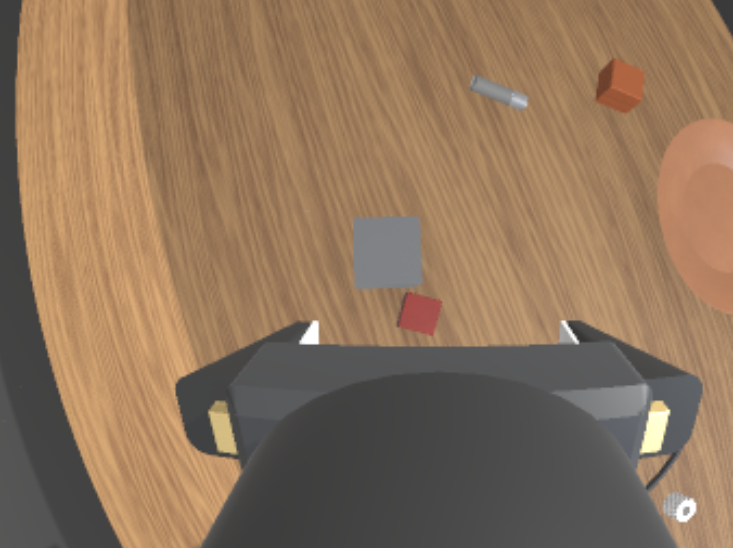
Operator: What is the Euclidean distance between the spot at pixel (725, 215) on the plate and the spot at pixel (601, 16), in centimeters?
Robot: ~23.9 centimetres
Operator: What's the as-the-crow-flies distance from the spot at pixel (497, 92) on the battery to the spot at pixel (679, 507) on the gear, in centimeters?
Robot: ~40.2 centimetres
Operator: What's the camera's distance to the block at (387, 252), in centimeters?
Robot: ~32 centimetres
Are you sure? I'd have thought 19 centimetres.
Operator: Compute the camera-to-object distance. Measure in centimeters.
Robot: ~32 centimetres
